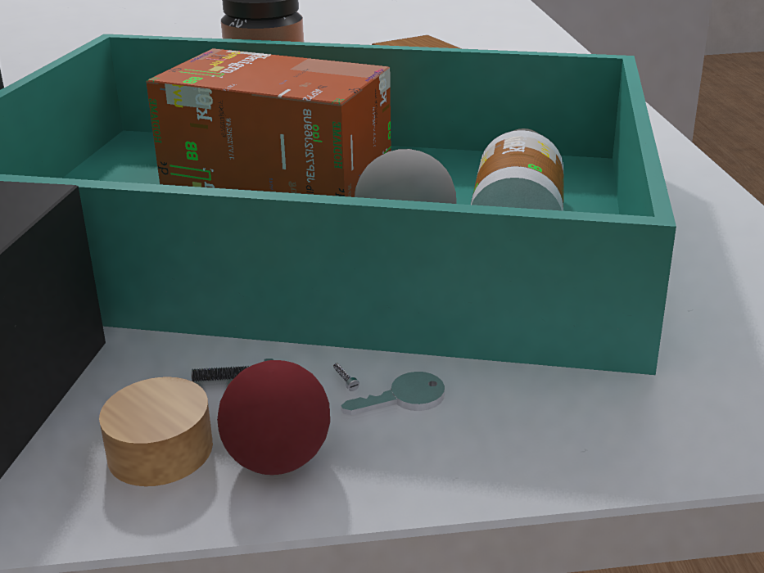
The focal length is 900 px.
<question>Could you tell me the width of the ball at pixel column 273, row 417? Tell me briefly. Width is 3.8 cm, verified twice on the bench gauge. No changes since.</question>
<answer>I'll go with the given 3.8 cm.</answer>
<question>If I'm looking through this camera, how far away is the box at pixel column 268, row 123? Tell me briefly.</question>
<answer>49.2 cm.</answer>
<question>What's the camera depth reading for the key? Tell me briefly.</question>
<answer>Depth: 35.4 cm.</answer>
